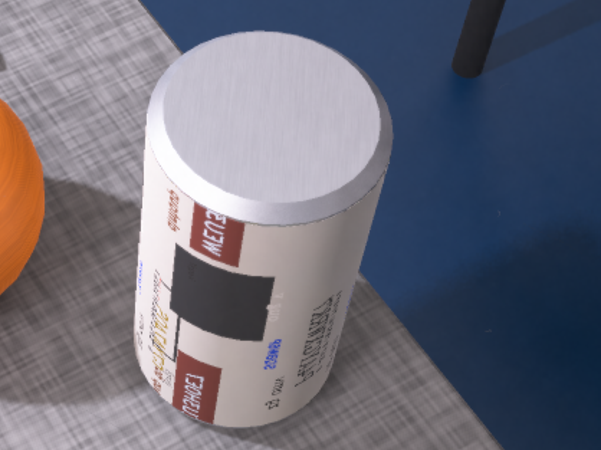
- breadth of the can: 2.5 inches
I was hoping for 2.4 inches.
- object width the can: 2.5 inches
